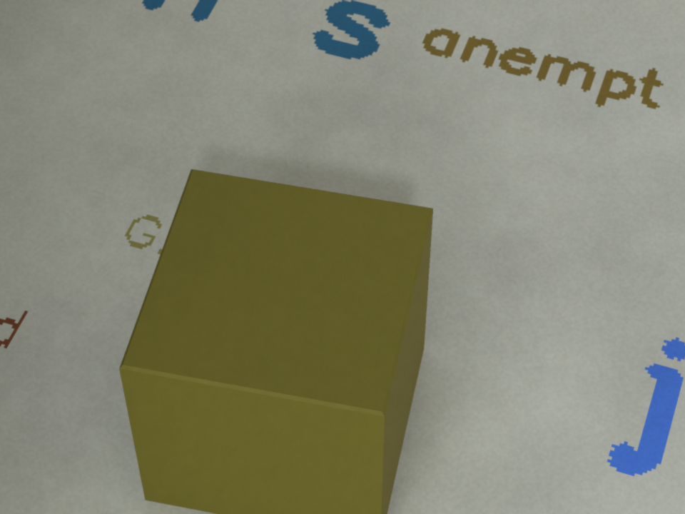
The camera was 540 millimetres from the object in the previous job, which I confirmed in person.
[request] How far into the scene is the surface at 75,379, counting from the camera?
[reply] 314 millimetres
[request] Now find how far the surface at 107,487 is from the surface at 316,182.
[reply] 83 millimetres
